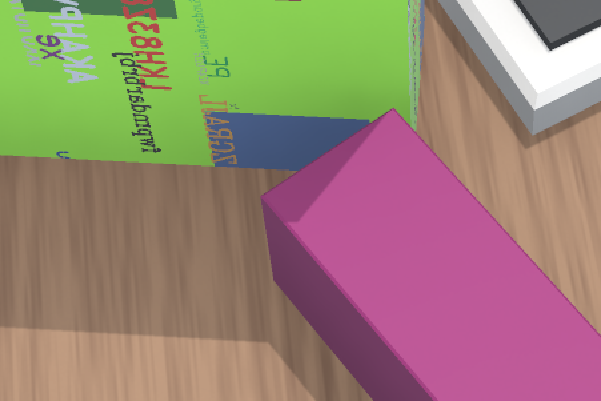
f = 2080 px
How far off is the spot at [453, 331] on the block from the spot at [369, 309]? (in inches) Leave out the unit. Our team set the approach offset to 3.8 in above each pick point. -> 0.6
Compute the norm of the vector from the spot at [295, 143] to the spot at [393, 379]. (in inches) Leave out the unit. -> 2.4
